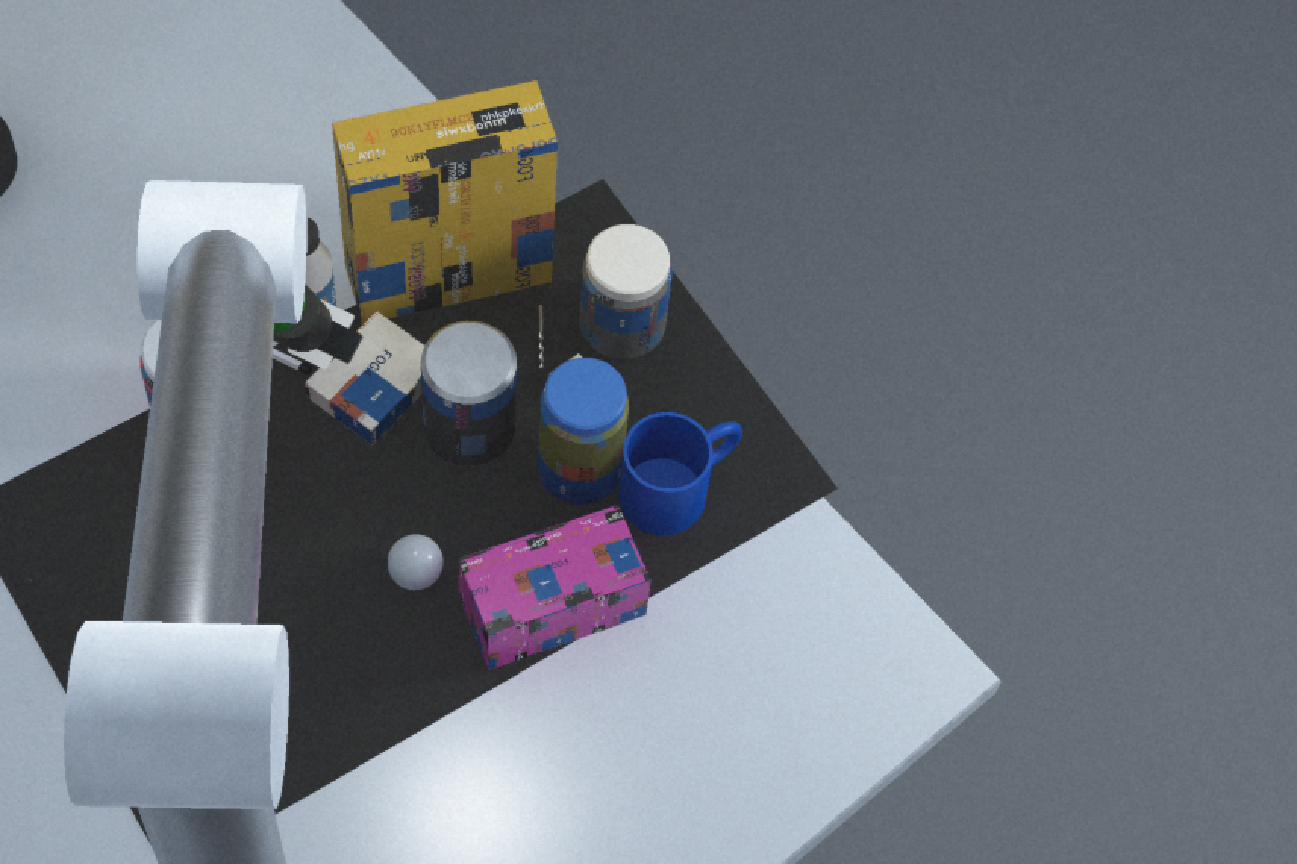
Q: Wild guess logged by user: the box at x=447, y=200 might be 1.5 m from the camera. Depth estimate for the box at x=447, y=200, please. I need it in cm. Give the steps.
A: True span ≈ 17.0 cm
Opposite edges: (341, 224), (555, 180)
Span in pixels = sqrt((555 - 341)^2 + (224 - 180)^2) = 218 px
Focal length ≈ 2410 px
Distance from the camera = focal length * true span / span in pixels = 2410 * 17.0 / 218 = 187.9 cm
